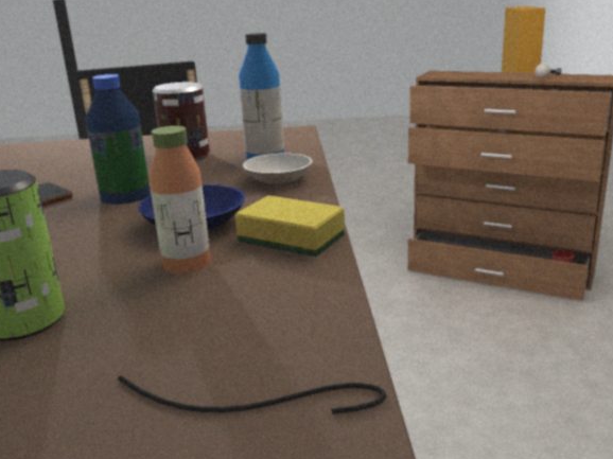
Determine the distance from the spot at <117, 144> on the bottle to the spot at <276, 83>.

About 252 millimetres.

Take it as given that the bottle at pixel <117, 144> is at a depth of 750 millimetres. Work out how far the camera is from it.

750 millimetres.

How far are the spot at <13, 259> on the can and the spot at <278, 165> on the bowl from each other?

About 453 millimetres.

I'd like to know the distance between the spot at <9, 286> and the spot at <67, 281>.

About 113 millimetres.

